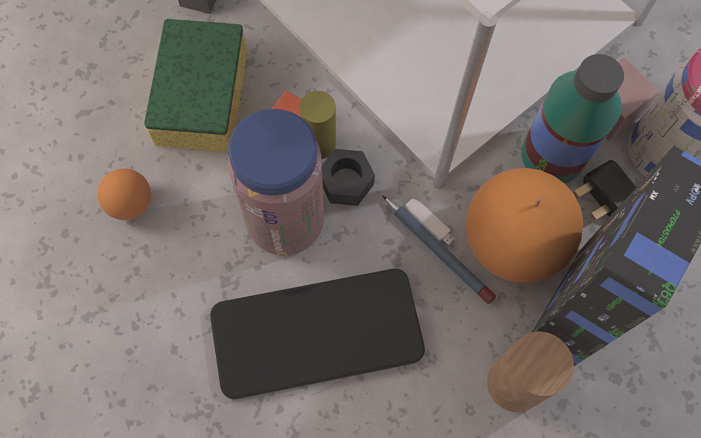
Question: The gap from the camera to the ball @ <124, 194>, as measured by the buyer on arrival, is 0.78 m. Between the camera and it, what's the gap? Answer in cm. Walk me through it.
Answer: Depth ≈ 78.0 cm (as stated)
Answer: 78.0 cm
